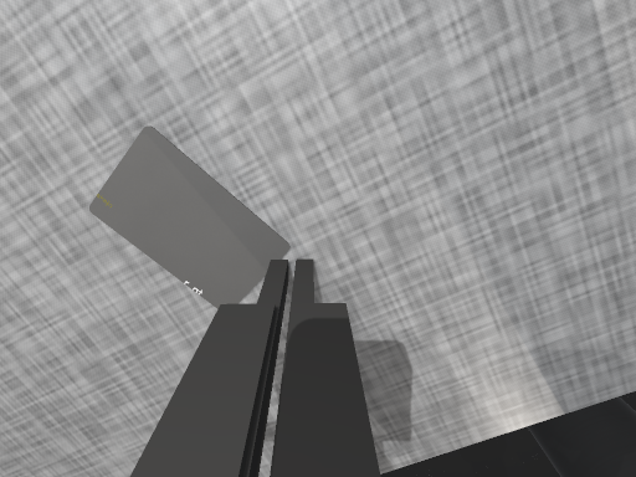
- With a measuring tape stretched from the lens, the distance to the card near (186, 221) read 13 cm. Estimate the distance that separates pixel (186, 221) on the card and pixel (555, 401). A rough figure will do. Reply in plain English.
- It comes to 19 cm.
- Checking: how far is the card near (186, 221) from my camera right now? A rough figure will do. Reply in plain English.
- That's given as 13 cm.
